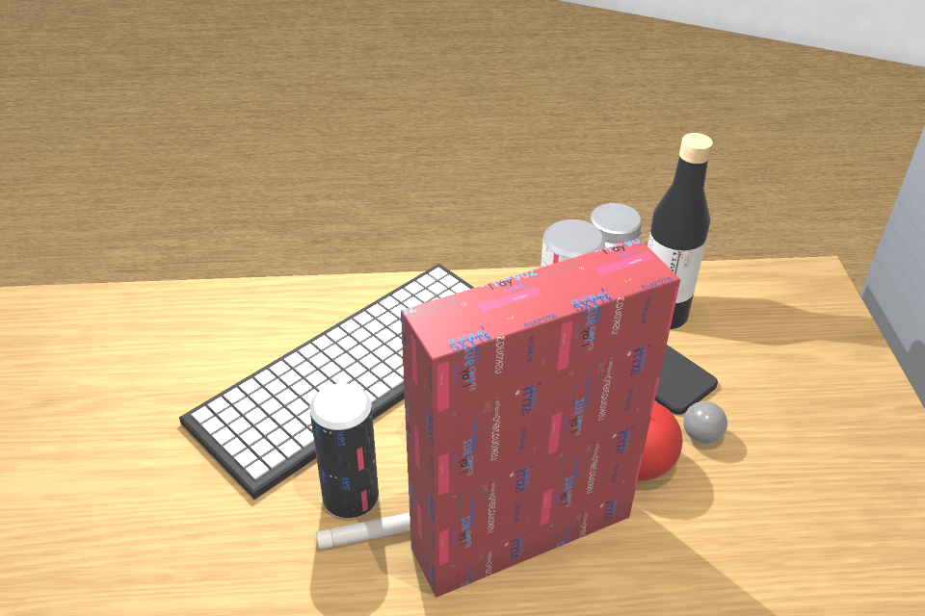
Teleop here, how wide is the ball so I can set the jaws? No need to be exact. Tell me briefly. Just about 4cm.
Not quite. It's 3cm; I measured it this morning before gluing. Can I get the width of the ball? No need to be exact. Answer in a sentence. The stated value is 3cm.
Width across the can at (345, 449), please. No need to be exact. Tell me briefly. 4cm wide.
